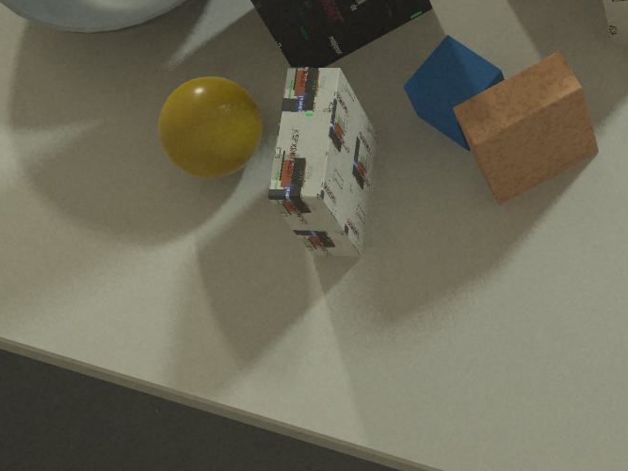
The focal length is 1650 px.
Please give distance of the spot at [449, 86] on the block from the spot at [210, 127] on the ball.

about 13.1 cm

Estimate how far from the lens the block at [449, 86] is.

about 89.7 cm

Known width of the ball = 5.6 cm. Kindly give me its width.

5.6 cm

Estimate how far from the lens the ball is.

about 89.2 cm

